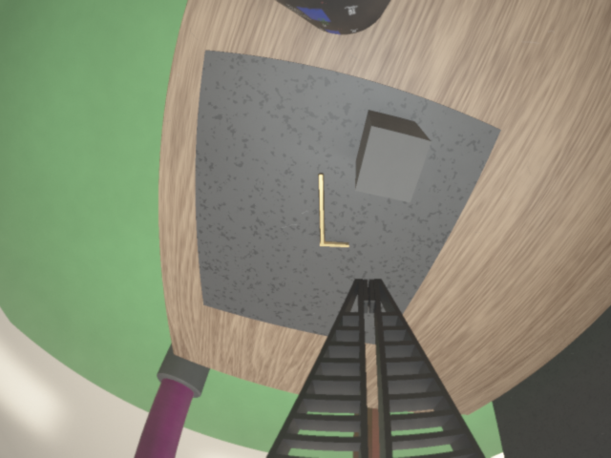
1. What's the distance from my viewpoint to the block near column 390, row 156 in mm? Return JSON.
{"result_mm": 140}
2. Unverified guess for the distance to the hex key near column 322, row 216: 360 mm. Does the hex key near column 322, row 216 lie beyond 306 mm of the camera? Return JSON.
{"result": false}
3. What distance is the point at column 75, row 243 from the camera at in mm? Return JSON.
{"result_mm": 1308}
